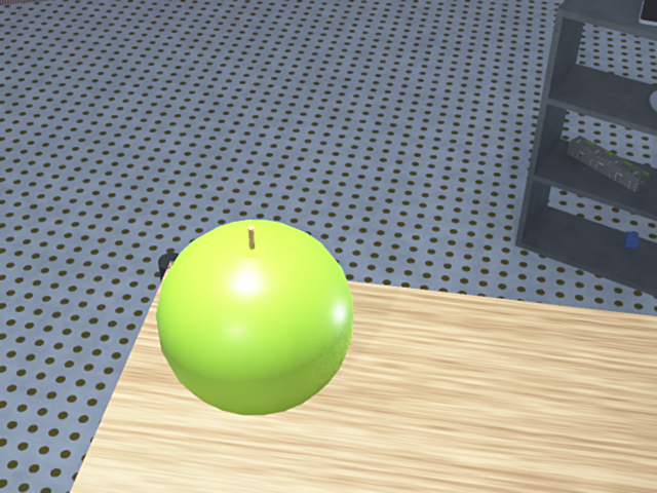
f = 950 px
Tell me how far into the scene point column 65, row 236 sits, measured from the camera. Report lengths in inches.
about 98.2 inches
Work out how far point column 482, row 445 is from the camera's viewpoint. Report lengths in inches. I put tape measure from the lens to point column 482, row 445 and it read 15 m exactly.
I think there's been a mix-up: it looks like 15.3 inches, not 15 m.
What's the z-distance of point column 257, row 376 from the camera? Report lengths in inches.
about 14 inches
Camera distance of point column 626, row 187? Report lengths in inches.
about 90.1 inches
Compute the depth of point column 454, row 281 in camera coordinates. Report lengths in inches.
about 93.5 inches
